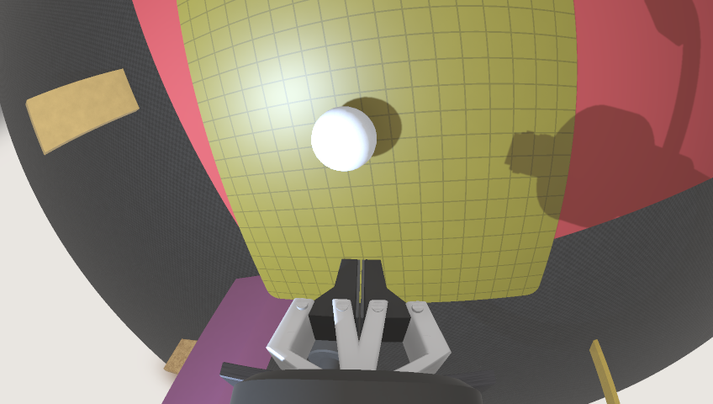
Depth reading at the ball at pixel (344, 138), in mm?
217 mm
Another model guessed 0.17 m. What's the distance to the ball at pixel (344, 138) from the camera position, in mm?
217 mm
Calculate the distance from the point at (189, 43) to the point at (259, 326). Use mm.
1391 mm
